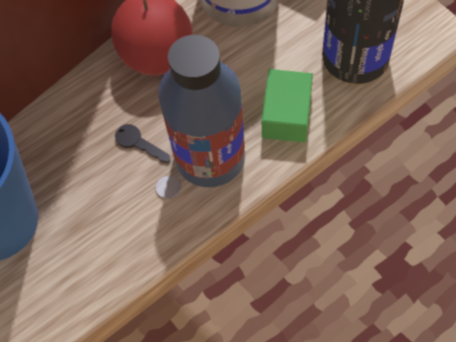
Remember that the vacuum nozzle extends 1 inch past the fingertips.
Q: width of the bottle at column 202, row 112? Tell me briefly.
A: The bottle at column 202, row 112: about 2 inches.
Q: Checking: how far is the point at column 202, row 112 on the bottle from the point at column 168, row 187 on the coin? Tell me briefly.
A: Approximately 3.7 inches.
